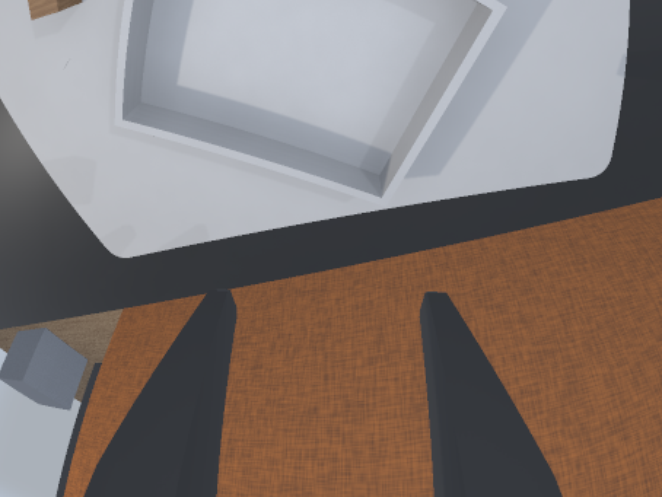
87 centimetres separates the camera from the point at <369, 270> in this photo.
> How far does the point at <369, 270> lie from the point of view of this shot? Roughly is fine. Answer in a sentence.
The stated value is 87 centimetres.
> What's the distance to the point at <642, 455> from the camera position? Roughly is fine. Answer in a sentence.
The camera is 37 centimetres from the point at <642, 455>.
